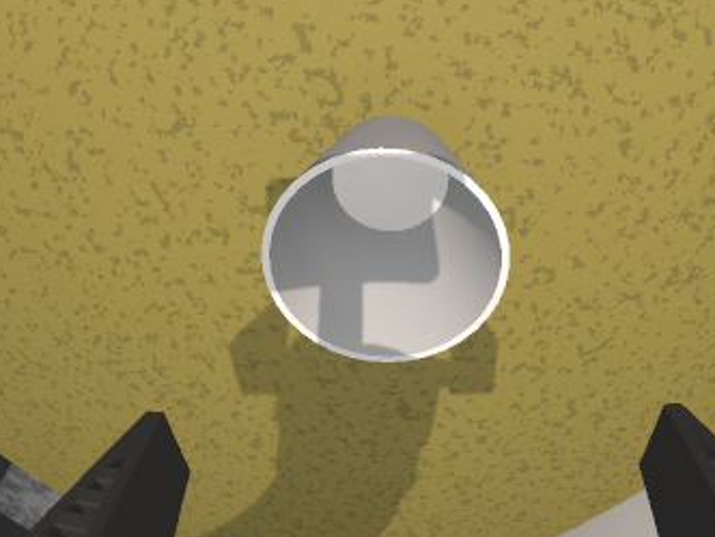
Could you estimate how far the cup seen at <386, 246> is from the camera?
About 276 millimeters
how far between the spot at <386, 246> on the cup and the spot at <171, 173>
About 123 millimeters
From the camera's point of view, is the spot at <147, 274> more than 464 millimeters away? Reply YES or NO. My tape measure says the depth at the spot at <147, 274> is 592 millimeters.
YES
